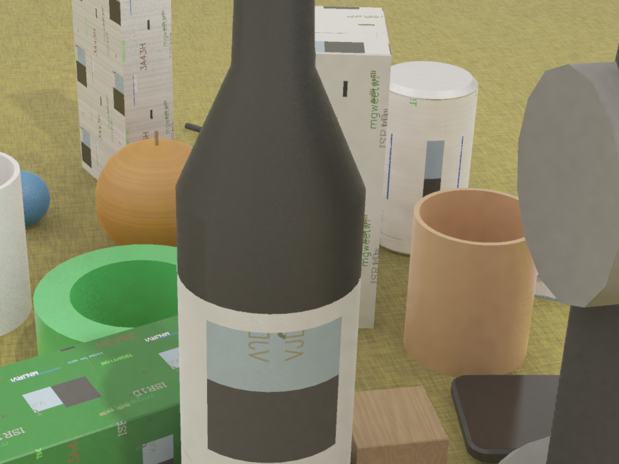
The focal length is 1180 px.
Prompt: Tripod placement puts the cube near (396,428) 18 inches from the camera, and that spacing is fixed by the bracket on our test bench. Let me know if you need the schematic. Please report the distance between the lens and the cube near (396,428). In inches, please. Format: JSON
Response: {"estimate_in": 18}

